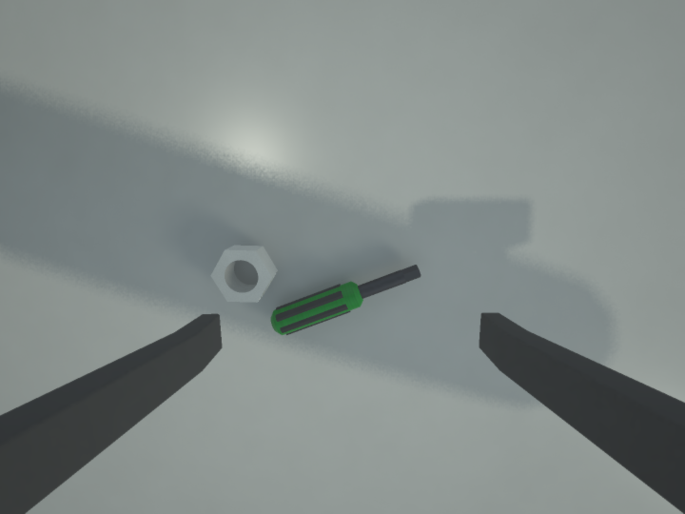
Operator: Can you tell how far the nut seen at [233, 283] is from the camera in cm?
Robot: 20.6 cm.
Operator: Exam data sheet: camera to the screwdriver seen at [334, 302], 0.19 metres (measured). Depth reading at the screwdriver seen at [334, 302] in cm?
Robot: 19 cm.
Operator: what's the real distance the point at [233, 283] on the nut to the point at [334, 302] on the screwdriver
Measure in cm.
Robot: 6.2 cm.
